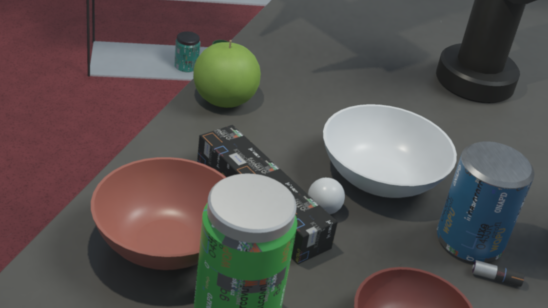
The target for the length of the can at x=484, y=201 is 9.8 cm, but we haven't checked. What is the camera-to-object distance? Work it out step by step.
Real size ≈ 12.6 cm
Endpoints: (460, 258), (505, 145)
Size in pixels = √((505 − 460)² + (258 − 145)²) = 122 px
Focal length ≈ 780 px
Distance = focal length × real size / size in pixels = 780 × 12.6 / 122 = 80.6 cm
